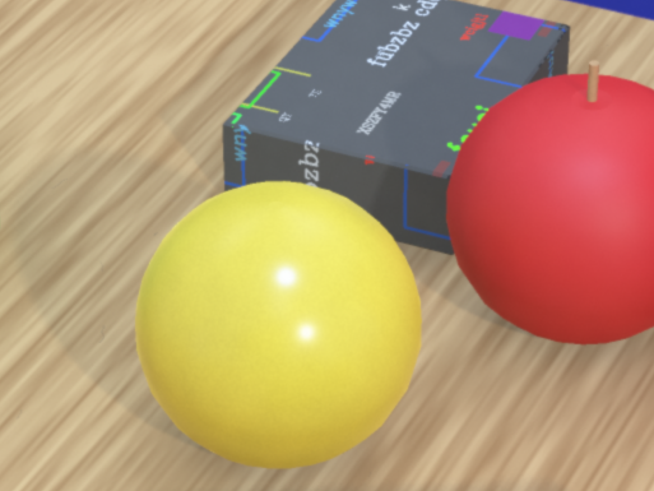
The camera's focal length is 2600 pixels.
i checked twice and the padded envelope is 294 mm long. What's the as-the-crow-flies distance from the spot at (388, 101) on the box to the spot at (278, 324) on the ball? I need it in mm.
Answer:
145 mm
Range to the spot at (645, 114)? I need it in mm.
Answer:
628 mm
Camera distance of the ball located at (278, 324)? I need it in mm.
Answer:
573 mm
